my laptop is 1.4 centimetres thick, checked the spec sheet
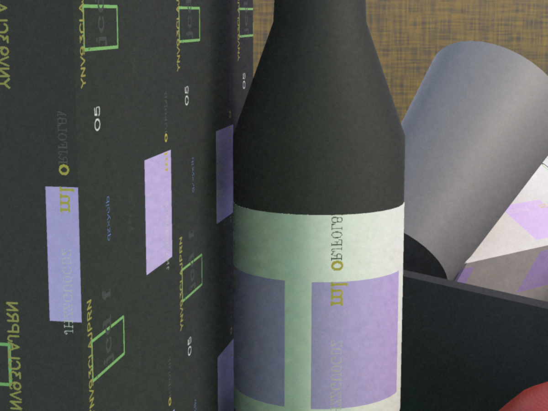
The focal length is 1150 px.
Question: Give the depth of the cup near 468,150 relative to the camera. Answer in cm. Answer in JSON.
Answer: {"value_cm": 53.7}

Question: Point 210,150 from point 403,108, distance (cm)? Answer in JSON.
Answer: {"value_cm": 58}

